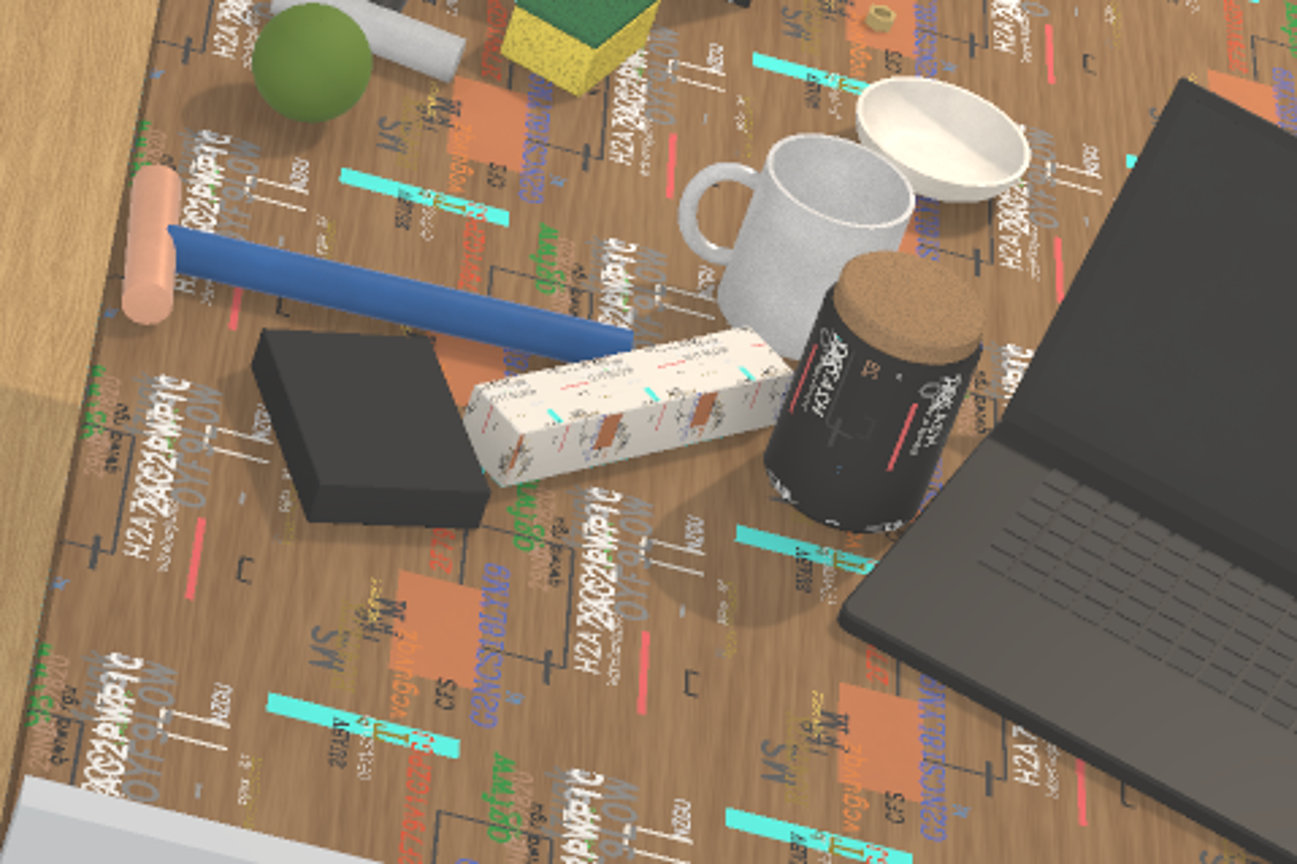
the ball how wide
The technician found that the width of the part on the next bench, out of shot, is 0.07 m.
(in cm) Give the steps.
Depth ≈ 335.3 cm
Endpoints: (253, 62), (369, 62)
Apparent span = 369 − 253 = 116 px
Focal length ≈ 6070 px
Physical span = depth × apparent span ÷ focal length = 335.3 × 116 ÷ 6070 = 6.4 cm
